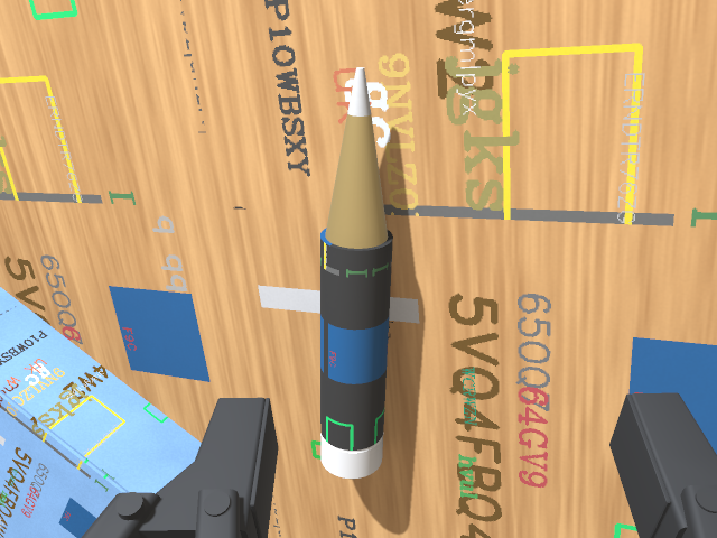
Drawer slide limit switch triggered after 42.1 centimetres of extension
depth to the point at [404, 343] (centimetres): 18.9
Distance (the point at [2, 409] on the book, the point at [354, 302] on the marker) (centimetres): 13
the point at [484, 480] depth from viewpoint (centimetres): 19.7
